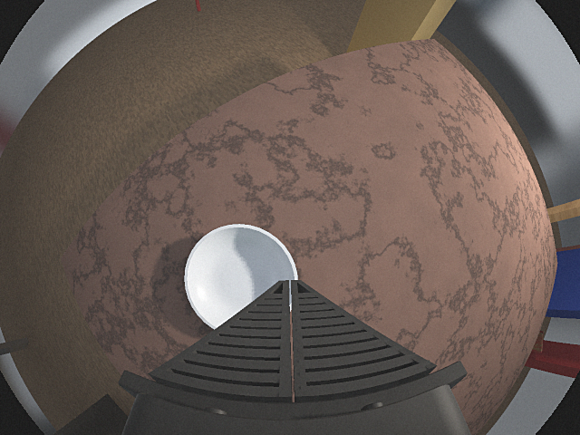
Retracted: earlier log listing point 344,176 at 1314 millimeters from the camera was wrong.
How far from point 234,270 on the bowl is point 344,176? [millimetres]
159 millimeters
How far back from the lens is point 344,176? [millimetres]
226 millimeters
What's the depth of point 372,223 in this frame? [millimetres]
219 millimeters
